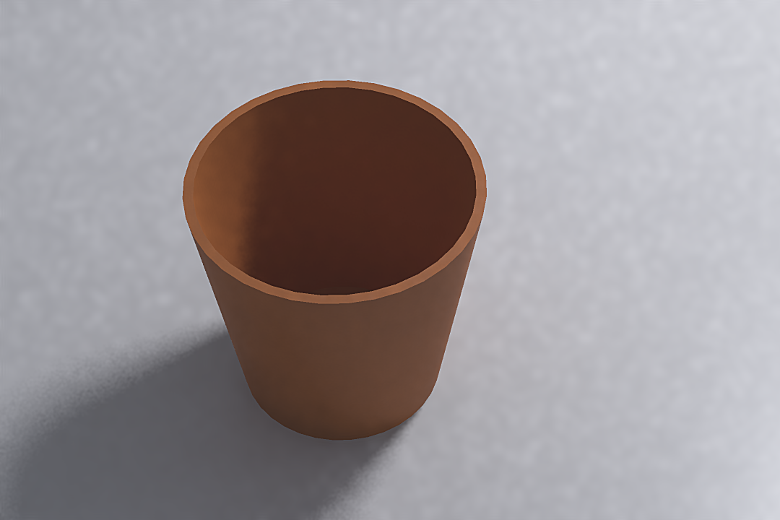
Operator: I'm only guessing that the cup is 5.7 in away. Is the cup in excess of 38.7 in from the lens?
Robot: No.
